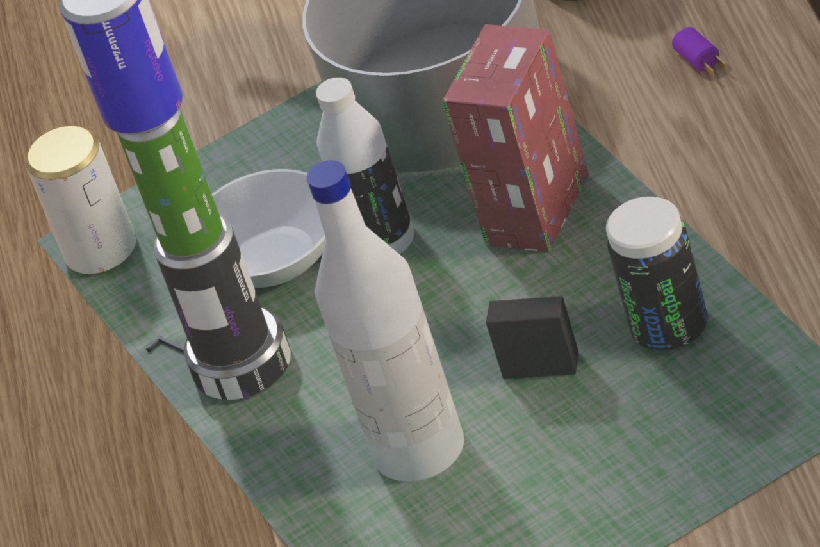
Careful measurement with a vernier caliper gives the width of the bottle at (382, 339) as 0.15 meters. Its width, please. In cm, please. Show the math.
Physical span = 15.0 cm (from the question)
Answer: 15.0 cm
